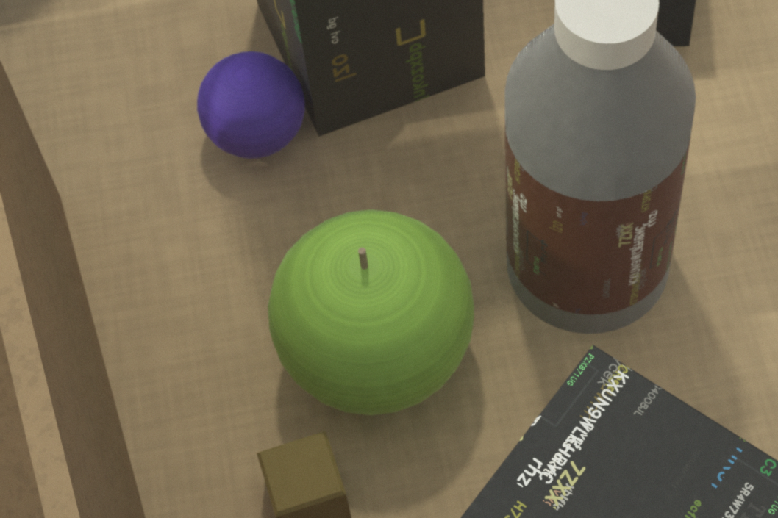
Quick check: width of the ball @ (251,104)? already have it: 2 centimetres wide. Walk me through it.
Real span ≈ 2.0 cm (from the question)
There's nothing to calculate: the width is 2.0 cm.
